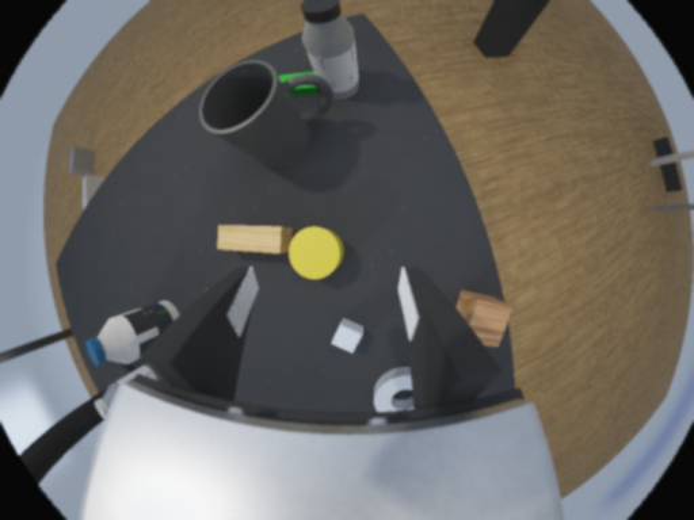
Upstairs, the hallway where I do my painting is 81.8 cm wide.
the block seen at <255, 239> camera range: 21.5 cm
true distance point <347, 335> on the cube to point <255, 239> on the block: 12.9 cm
